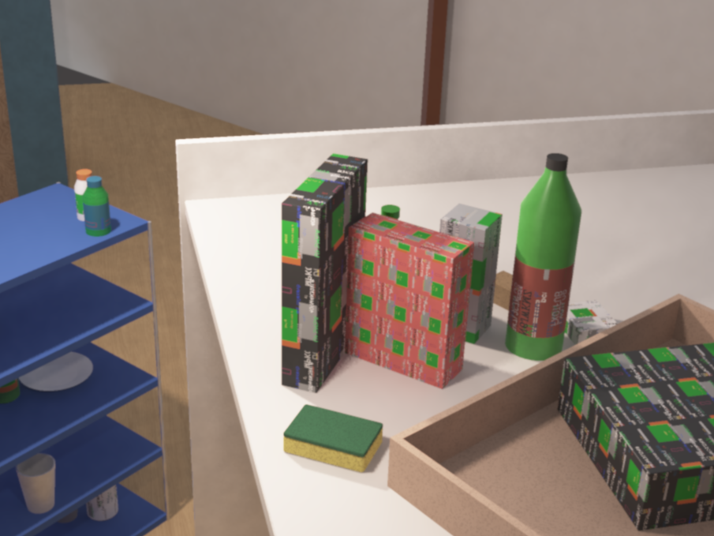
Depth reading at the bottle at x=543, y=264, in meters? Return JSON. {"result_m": 1.57}
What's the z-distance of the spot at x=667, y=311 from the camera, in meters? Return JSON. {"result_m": 1.66}
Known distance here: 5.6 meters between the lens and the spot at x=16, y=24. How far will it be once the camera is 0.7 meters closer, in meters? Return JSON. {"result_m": 4.9}
